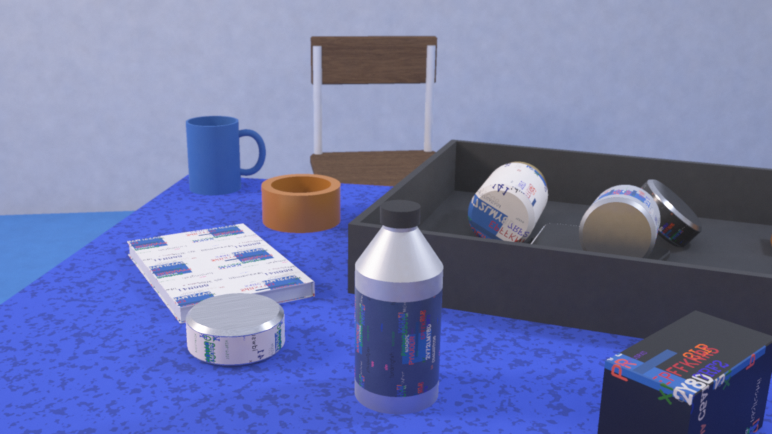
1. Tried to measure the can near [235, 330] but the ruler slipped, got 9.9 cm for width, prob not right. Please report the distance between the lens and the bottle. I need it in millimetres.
roughly 632 millimetres
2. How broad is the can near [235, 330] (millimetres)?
roughly 82 millimetres
